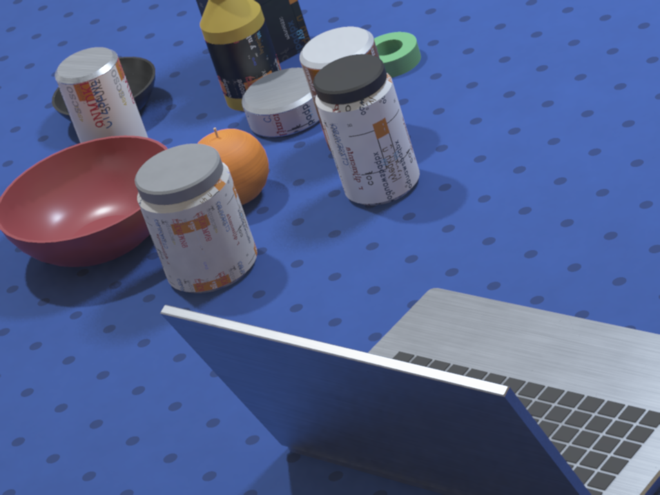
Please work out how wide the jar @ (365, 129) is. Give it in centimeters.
My estimate is 7 centimeters.
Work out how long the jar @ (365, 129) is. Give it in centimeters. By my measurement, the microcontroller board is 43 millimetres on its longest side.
close to 14 centimeters
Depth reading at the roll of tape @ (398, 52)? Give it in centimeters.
Close to 236 centimeters.
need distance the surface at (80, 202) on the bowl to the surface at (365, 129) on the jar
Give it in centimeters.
Around 34 centimeters.
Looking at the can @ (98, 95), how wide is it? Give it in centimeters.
I'd put it at 6 centimeters.
